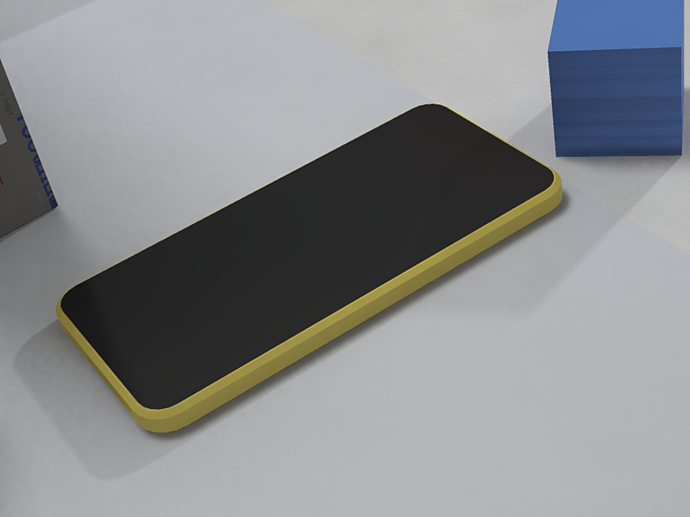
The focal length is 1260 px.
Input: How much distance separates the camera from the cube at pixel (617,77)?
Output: 369 millimetres from the camera.
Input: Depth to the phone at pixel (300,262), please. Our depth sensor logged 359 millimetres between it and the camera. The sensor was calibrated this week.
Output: Using the given value, 359 millimetres.
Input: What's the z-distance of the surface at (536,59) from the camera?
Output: It's 439 millimetres away.
